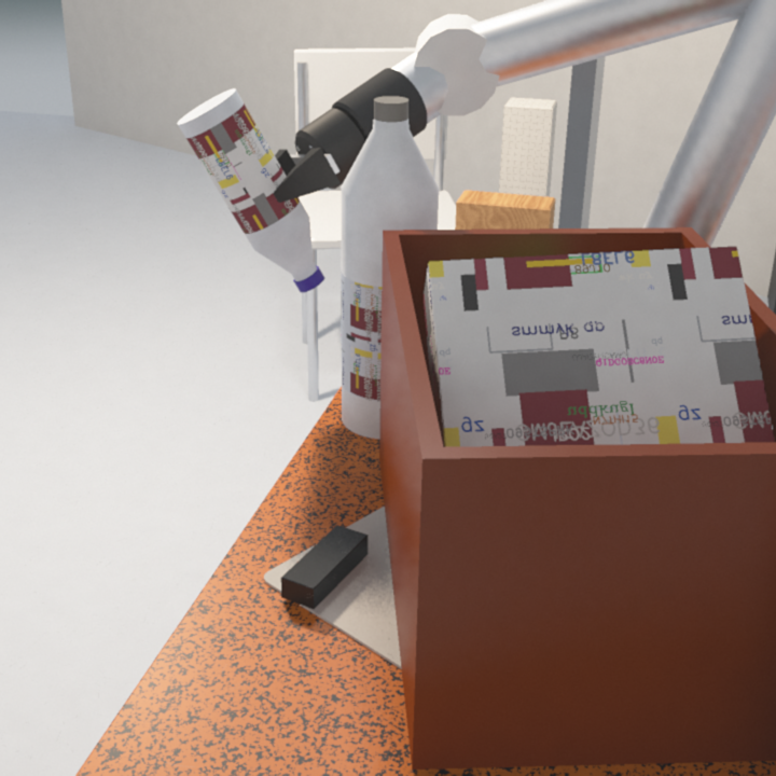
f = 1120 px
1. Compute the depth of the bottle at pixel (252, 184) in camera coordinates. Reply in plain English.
About 1.07 metres from the camera.
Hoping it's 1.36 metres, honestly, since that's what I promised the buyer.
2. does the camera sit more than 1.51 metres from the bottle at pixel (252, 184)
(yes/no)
no
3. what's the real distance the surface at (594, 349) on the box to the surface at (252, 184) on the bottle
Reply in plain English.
Around 0.47 metres, point to point.
